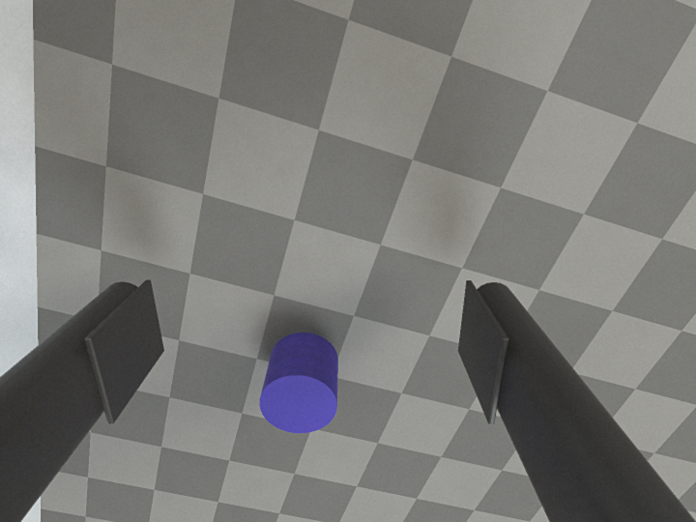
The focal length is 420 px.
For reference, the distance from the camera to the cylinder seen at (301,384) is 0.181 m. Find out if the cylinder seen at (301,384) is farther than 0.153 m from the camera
yes
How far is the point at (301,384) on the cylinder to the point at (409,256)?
0.073 m
